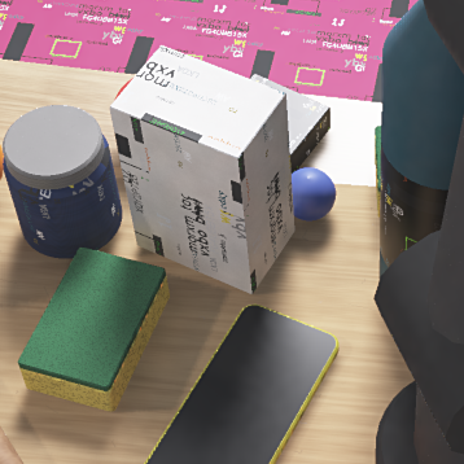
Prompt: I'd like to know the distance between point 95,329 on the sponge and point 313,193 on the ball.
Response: 18.6 cm

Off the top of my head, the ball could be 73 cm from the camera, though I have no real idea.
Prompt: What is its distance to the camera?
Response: 106.8 cm

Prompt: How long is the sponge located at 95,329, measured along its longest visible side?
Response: 10.6 cm

